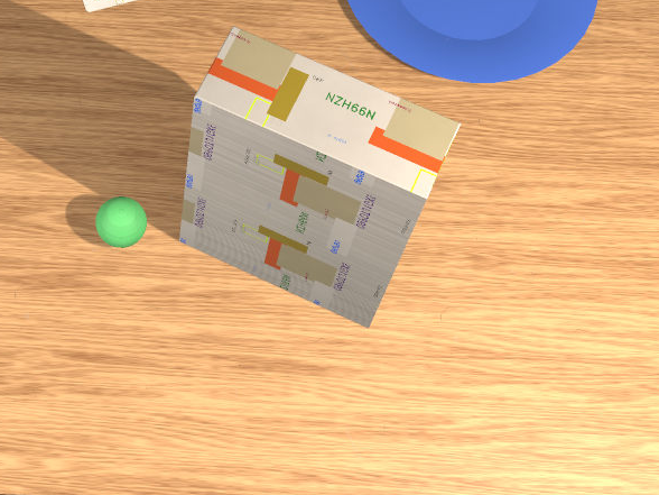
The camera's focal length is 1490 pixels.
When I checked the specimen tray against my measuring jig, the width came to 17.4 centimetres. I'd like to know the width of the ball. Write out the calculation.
Distance from the camera ≈ 114.6 cm
Endpoints: (95, 222), (146, 222)
Size in pixels = 146 - 95 = 51 px
True size = distance from the camera · size in pixels / focal length = 114.6 · 51 / 1490 = 3.9 cm
